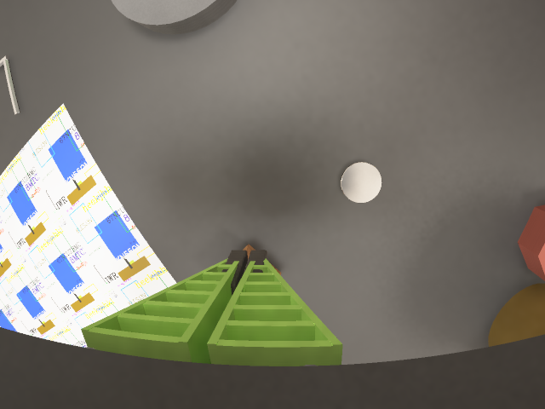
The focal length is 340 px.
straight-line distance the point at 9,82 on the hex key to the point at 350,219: 0.2 metres.
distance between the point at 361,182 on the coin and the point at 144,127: 0.1 metres.
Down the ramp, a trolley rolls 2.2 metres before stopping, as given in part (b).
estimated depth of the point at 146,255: 0.17 metres.
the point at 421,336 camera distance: 0.17 metres.
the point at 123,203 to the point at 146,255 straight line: 0.03 metres.
